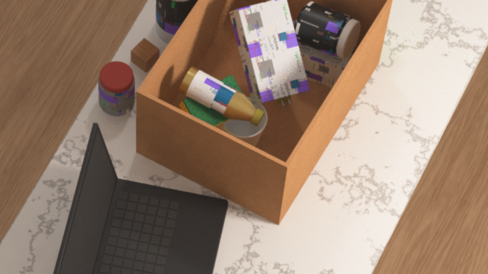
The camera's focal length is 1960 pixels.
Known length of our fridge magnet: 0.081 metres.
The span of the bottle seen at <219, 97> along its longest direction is 0.16 metres.
